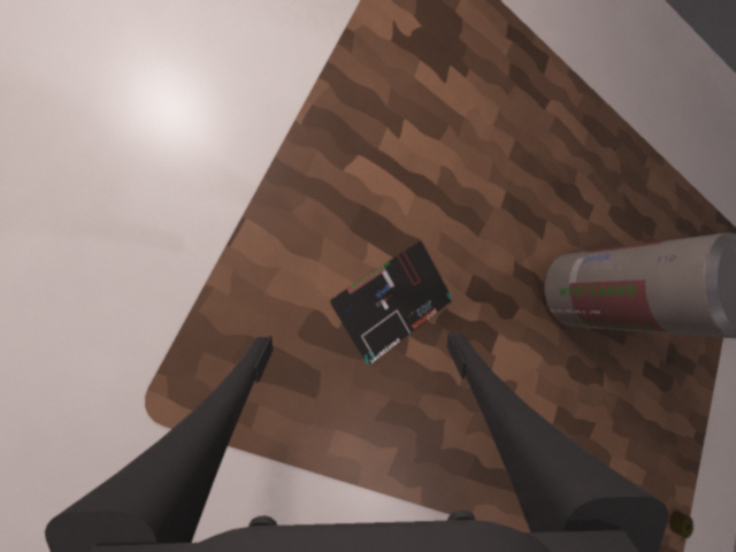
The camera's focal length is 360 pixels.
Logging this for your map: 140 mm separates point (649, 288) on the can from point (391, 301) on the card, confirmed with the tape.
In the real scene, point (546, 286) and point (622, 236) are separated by 104 mm, point to point.
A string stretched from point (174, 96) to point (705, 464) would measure 502 mm.
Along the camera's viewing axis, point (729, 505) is 343 mm out.
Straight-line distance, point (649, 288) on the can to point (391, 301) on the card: 140 mm.
